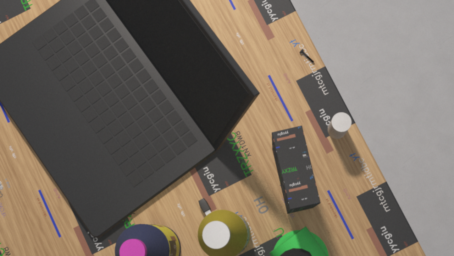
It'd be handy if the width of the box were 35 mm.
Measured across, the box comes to 40 mm.
